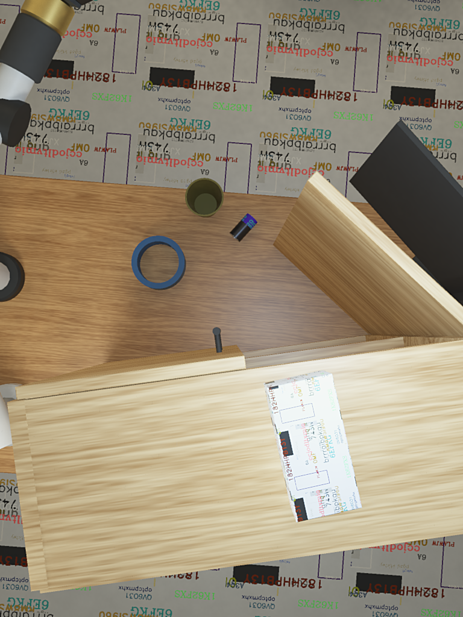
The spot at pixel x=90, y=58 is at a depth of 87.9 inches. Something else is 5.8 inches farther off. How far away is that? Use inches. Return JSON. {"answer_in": 93.7}
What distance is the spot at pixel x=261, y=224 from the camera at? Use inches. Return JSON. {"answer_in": 54.2}
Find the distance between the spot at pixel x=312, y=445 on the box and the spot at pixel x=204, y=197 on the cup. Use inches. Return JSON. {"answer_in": 30.1}
